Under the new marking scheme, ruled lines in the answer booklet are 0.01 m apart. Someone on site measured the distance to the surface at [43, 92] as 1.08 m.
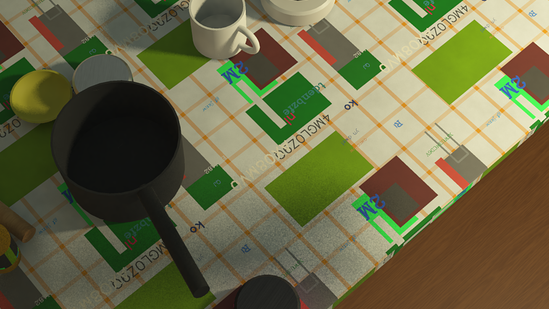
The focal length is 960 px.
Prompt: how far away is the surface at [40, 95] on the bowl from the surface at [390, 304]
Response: roughly 0.75 m

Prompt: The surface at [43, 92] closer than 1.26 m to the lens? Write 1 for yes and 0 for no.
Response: 1

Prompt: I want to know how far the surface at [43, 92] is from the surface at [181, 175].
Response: roughly 0.2 m

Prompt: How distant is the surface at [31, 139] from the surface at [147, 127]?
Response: roughly 0.13 m

